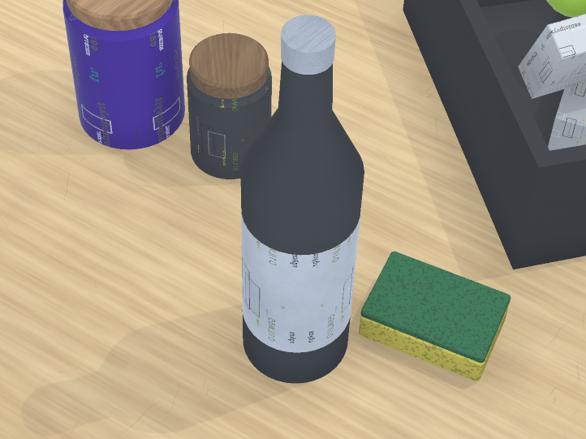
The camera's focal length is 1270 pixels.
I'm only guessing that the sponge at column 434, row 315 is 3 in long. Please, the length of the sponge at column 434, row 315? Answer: It's 3.8 in long.
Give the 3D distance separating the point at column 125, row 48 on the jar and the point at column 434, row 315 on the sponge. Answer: I get 11.8 in.
